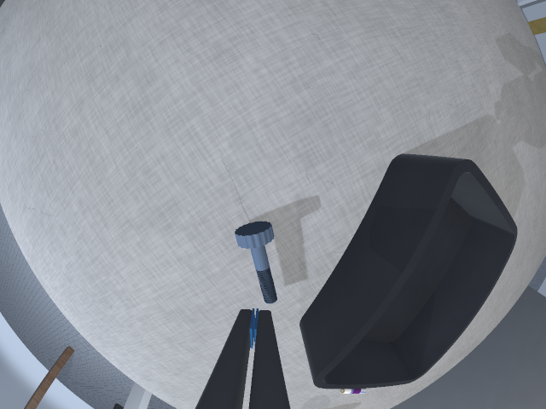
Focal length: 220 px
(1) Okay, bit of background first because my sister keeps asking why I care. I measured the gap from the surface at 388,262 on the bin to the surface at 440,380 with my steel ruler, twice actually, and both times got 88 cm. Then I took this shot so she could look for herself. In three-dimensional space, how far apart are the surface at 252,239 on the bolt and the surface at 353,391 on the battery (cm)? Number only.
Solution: 30.1
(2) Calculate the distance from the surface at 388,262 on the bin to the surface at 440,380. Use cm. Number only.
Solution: 88
